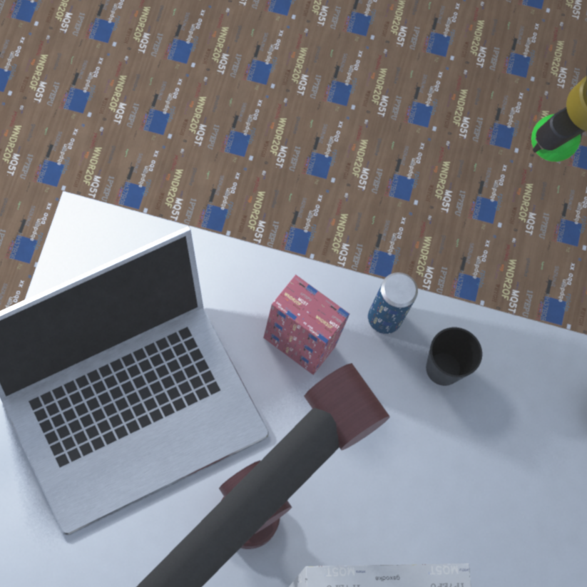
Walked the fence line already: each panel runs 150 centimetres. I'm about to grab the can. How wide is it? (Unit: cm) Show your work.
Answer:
Distance: about 180.1 cm
Opposite edges: (376, 295), (408, 311)
Span in pixels = sqrt((408 - 376)^2 + (311 - 295)^2) = 36 px
Focal length: about 1250 px
Real span = distance * span in pixels / focal length = 180.1 * 36 / 1250 = 5.2 cm
